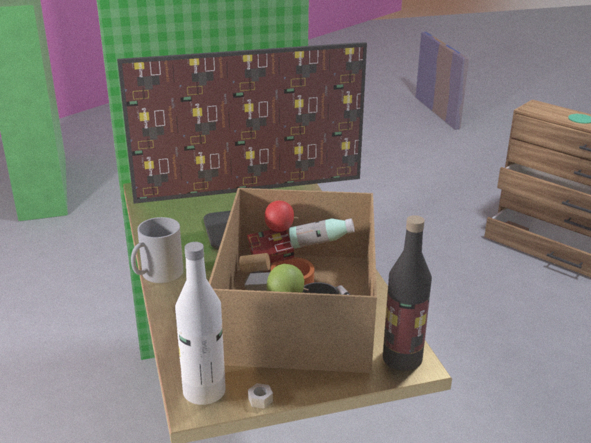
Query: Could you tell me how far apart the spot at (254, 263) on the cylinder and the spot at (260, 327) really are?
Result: Around 23 cm
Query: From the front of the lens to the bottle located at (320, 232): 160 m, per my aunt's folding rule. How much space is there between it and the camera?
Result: It looks closer to 161 cm, so I'd double-check that 160 m.
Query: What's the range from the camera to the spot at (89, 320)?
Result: Around 255 cm
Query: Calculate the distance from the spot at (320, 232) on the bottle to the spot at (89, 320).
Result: Around 125 cm
